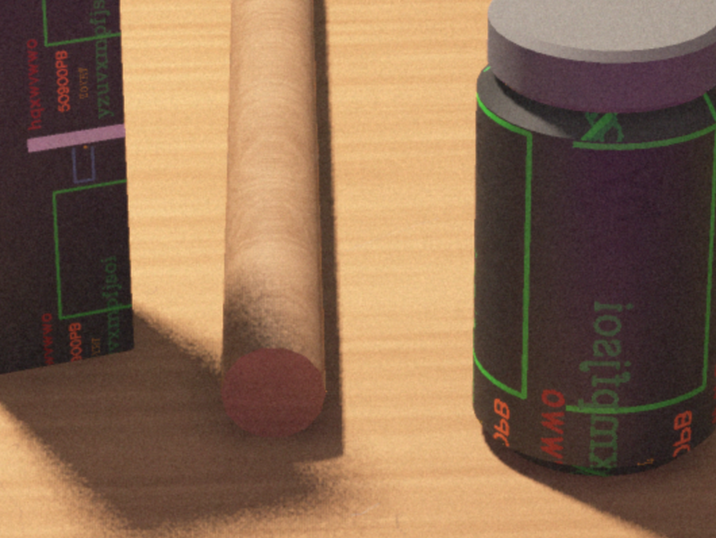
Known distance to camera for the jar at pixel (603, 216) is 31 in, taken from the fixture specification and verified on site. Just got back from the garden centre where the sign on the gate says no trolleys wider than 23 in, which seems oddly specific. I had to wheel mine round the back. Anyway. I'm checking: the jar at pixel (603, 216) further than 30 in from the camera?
yes
